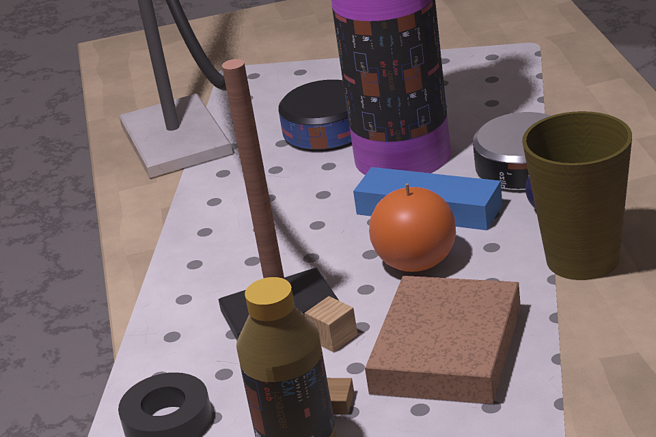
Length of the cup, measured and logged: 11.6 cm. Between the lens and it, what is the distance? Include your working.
Physical size ≈ 11.6 cm (as stated)
Edge pixels: (577, 111), (577, 279)
Apparent size = 279 - 111 = 168 px
Focal length ≈ 1410 px
Distance = focal length * physical size / apparent size = 1410 * 11.6 / 168 = 97.4 cm
